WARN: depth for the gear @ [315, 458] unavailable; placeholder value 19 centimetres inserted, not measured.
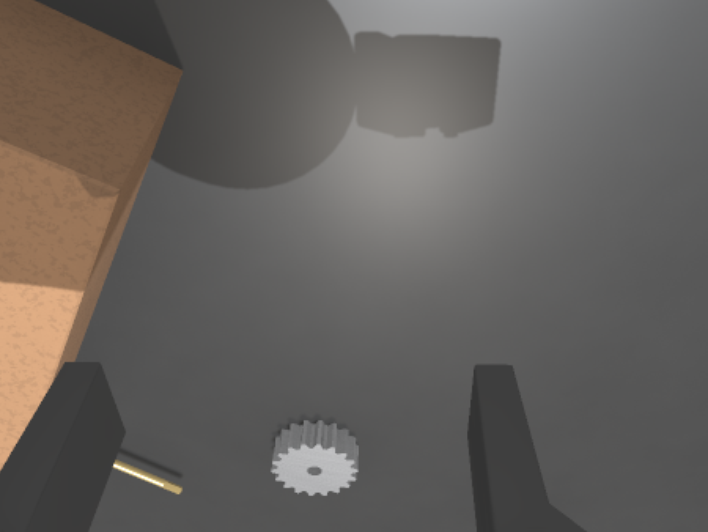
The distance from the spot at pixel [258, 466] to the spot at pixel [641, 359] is 19.6 centimetres.
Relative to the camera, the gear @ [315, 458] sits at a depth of 33.7 centimetres.
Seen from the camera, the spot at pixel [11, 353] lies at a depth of 21.3 centimetres.
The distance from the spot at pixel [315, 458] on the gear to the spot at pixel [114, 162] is 20 centimetres.
